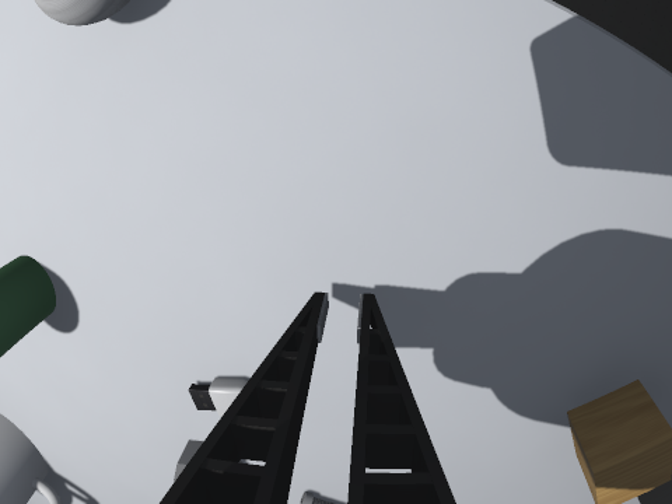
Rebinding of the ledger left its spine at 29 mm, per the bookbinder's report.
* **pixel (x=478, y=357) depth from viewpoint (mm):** 151
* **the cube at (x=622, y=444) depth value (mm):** 126
